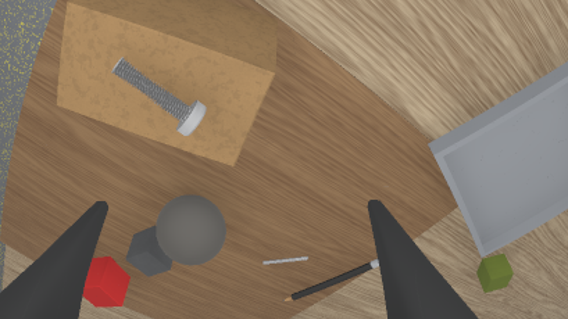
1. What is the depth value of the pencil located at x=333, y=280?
Approximately 14.4 inches.
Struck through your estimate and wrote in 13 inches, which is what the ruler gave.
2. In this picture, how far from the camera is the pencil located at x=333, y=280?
You said it's 13 inches.
